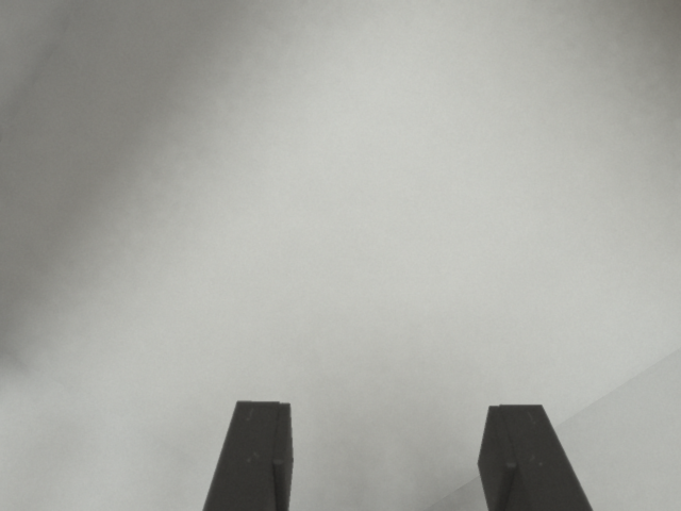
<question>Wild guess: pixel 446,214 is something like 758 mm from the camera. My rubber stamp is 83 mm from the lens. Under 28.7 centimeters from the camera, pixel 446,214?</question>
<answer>yes</answer>
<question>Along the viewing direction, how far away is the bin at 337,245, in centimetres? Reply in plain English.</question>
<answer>About 18.7 centimeters from the camera.</answer>
